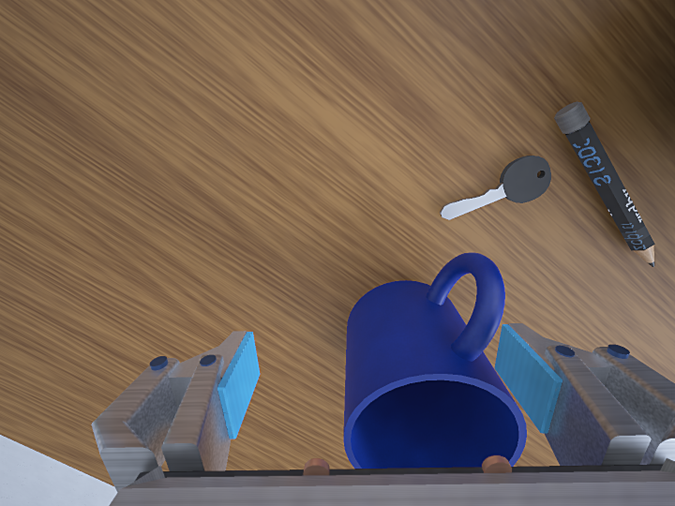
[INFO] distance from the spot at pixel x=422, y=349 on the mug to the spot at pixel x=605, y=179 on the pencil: 12.5 cm
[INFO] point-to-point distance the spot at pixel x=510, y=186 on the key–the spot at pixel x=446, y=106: 5.3 cm
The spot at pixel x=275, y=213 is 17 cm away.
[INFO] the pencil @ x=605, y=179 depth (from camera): 14.4 cm
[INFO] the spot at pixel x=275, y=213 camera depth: 17 cm
